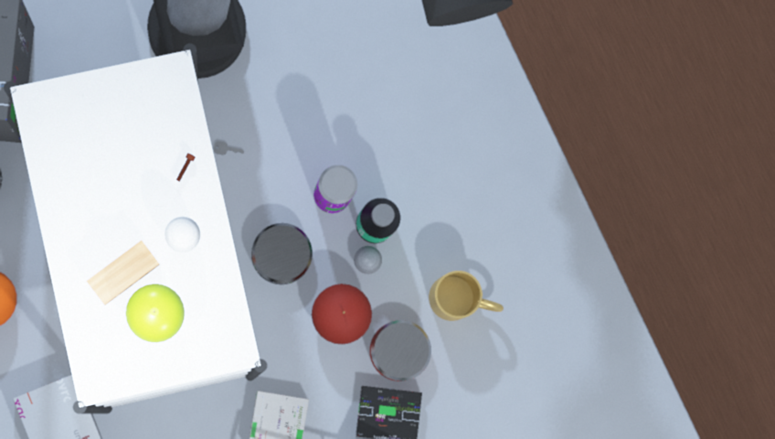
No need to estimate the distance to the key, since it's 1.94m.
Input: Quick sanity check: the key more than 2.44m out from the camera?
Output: no
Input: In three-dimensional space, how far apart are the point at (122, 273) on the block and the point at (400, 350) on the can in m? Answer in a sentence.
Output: From the point at (122, 273) on the block to the point at (400, 350) on the can it is 0.47m.
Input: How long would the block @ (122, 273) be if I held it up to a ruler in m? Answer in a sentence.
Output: The span of the block @ (122, 273) along its longest direction is 0.05m.
